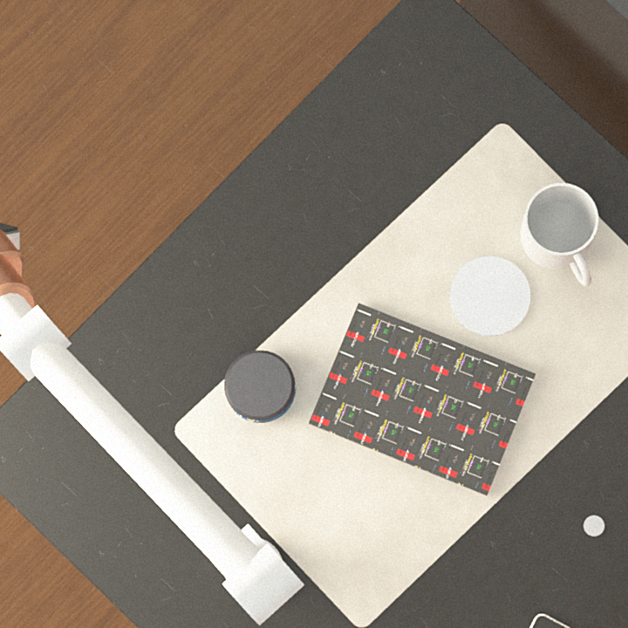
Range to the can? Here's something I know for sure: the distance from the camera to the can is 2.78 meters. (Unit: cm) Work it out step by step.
Depth = 278.0 cm (your figure)
No estimate is needed, so the answer is 278.0 cm.
